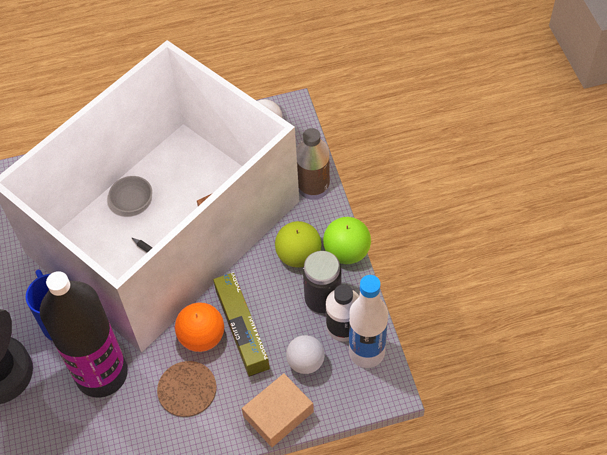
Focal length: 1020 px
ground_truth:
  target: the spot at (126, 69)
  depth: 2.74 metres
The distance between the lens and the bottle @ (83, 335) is 1.39 metres.
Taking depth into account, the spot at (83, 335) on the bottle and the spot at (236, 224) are 0.33 metres apart.
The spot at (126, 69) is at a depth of 2.74 metres.
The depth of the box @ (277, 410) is 1.5 metres.
